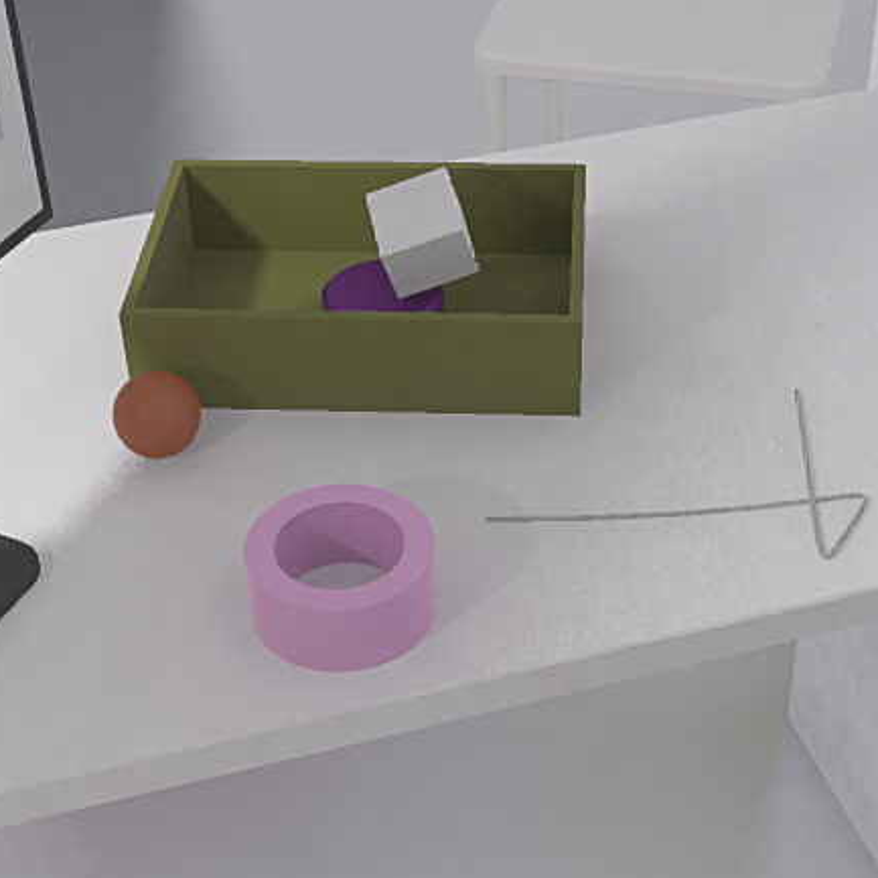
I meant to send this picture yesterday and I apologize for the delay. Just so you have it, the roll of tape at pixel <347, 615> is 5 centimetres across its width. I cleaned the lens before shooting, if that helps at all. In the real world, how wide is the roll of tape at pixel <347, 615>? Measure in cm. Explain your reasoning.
Real size ≈ 5.0 cm, as given
No estimate is needed, so the answer is 5.0 cm.
